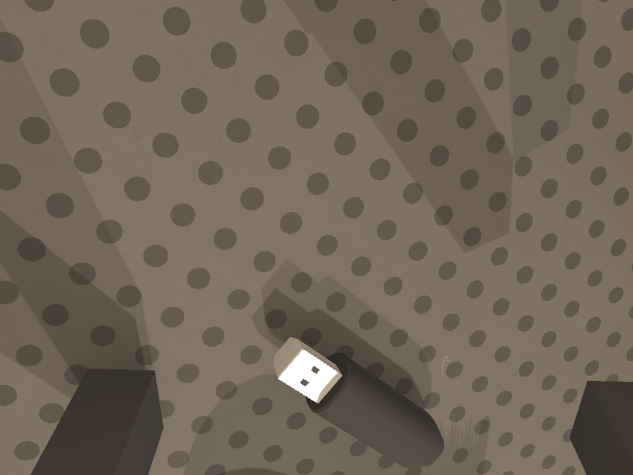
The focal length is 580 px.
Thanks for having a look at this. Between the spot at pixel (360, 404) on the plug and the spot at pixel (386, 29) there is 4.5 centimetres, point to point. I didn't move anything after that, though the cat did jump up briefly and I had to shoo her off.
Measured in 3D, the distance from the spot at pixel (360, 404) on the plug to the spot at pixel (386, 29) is 4.5 centimetres.
